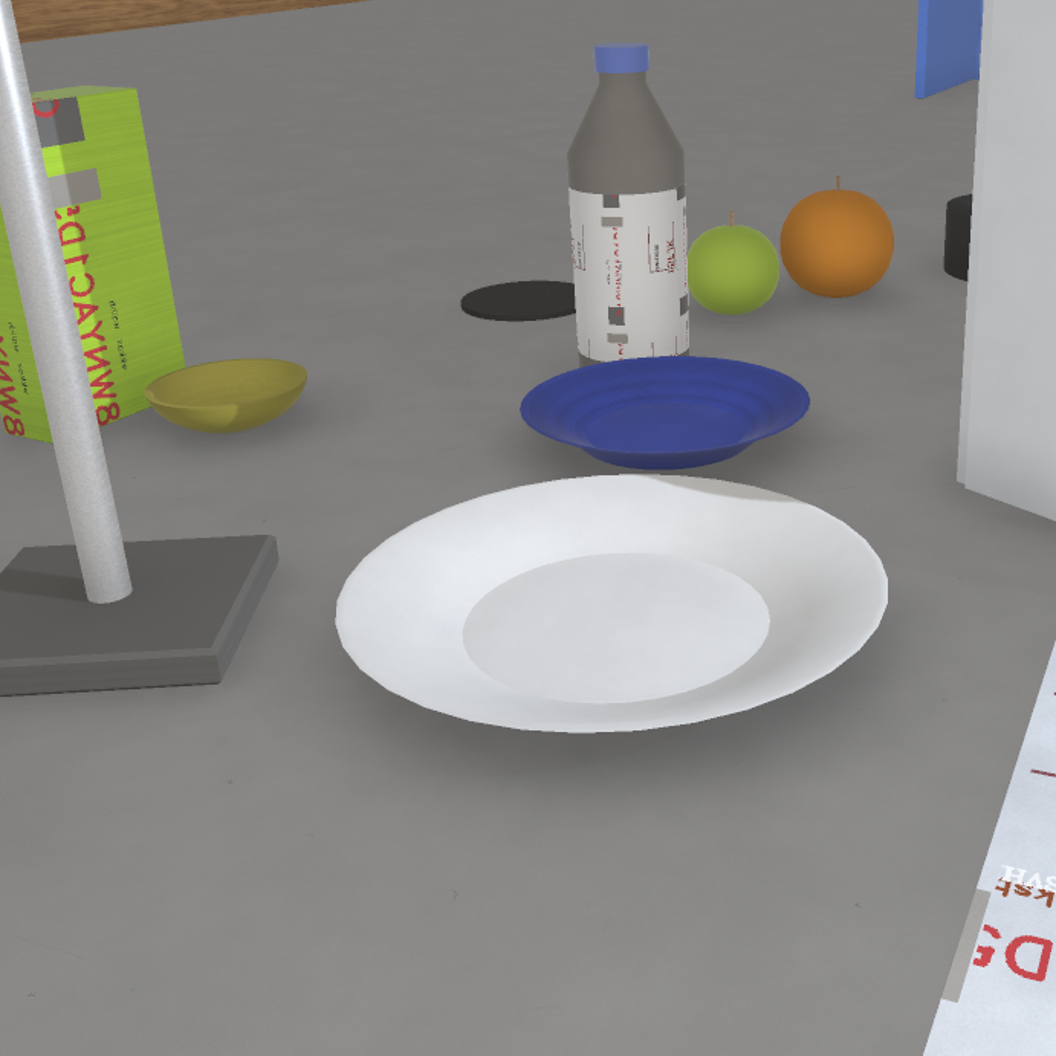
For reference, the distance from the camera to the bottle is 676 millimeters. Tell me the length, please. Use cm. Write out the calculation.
Distance = 67.6 cm (from the question)
Endpoints: (619, 42), (636, 357)
Span in pixels = sqrt((636 - 619)**2 + (357 - 42)**2) = 315 px
Focal length ~ 1340 px
Real span = distance * span in pixels / focal length = 67.6 * 315 / 1340 = 15.9 cm
